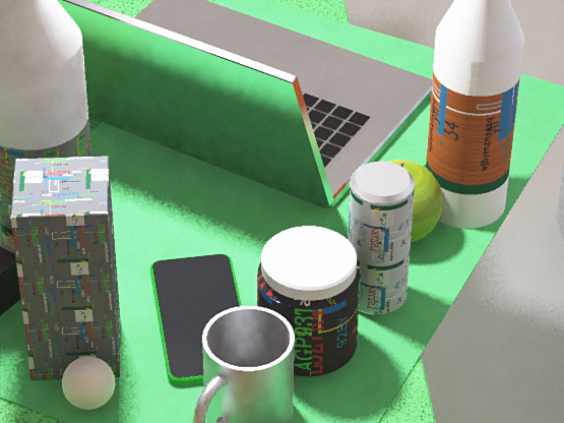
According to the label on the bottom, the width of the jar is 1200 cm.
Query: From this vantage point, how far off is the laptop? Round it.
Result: Roughly 155 cm
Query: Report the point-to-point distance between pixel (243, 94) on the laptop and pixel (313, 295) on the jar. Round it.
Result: Roughly 21 cm
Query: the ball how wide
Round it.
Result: Roughly 4 cm
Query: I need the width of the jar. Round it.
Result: That 1200 cm doesn't fit this picture. I'd estimate 8 cm.
